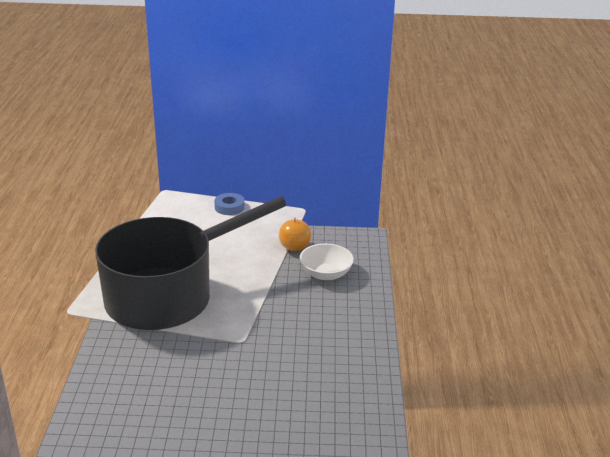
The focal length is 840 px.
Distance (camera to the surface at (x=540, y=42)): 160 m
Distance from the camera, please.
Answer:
That 160 m doesn't fit this picture. I'd estimate 5.47 m.
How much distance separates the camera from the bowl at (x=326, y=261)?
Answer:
About 1.67 m
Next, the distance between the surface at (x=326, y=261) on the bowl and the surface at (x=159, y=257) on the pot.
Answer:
About 0.33 m
